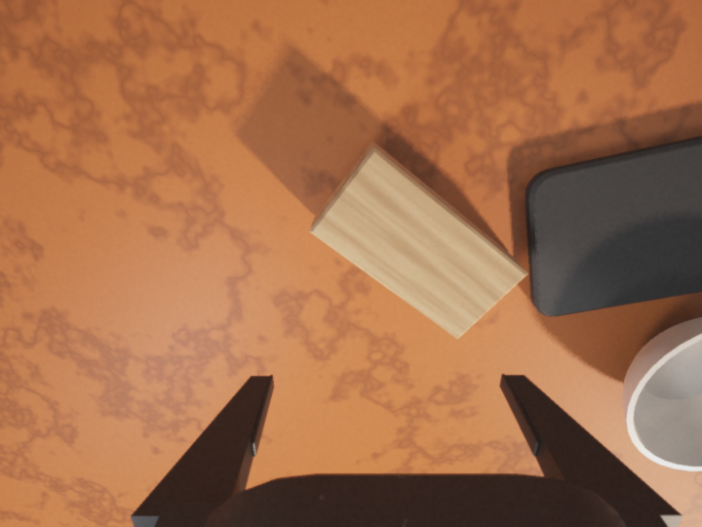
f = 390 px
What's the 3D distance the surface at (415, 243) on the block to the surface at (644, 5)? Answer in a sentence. Going straight from the surface at (415, 243) on the block to the surface at (644, 5) covers 12.7 centimetres.
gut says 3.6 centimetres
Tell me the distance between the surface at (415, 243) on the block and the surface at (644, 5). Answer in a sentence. The Euclidean distance from the surface at (415, 243) on the block to the surface at (644, 5) measures 12.7 centimetres.
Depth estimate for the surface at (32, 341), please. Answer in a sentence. The distance from the camera to the surface at (32, 341) is 22.6 centimetres.
